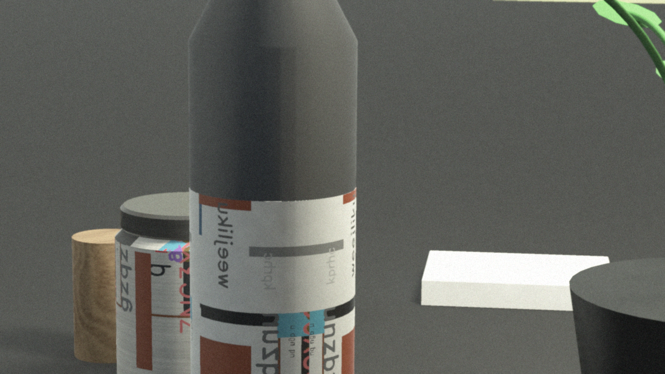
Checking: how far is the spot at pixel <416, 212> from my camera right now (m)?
About 1.54 m.
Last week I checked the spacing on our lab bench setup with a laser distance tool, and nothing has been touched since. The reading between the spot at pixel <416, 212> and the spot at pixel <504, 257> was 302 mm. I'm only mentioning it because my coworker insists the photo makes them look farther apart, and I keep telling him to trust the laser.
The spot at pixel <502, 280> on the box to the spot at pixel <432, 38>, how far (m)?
Straight line: 2.6 m.
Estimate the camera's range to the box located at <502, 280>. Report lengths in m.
The depth is 1.166 m.
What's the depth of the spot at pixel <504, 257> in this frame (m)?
The camera is 1.244 m from the spot at pixel <504, 257>.
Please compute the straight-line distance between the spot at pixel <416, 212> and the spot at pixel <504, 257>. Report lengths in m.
The answer is 0.302 m.
